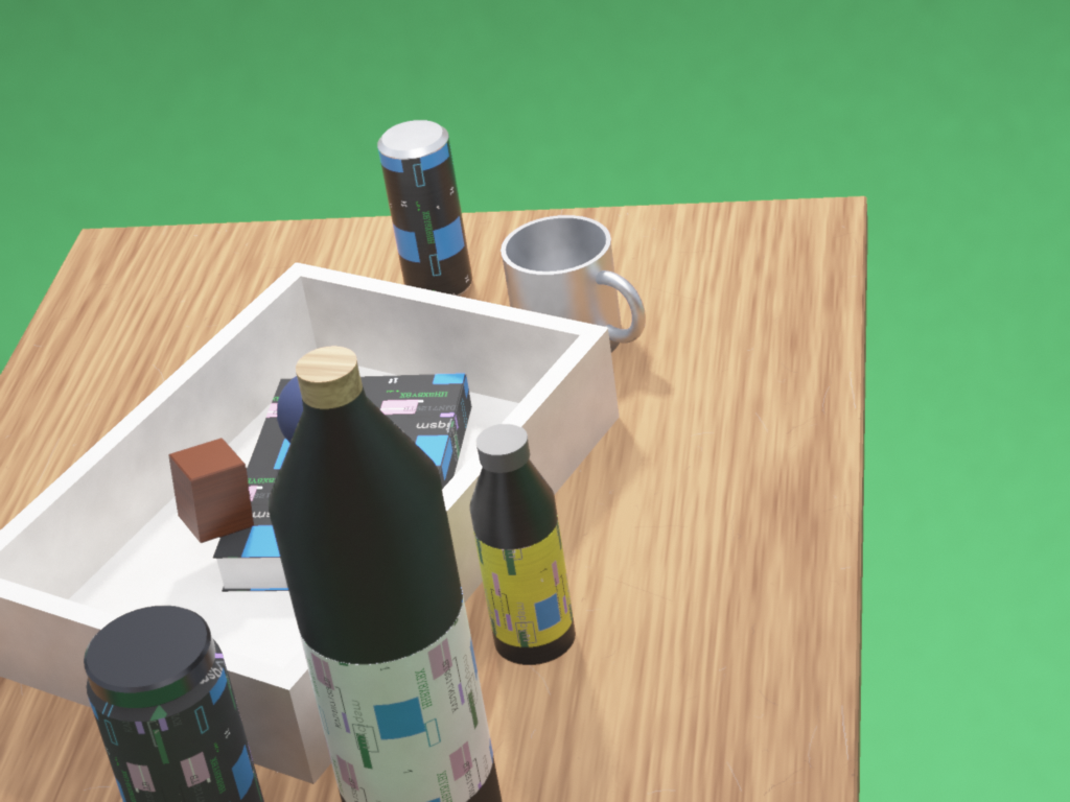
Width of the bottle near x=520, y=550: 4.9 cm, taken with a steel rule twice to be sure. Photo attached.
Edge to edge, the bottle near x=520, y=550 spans 4.9 cm.
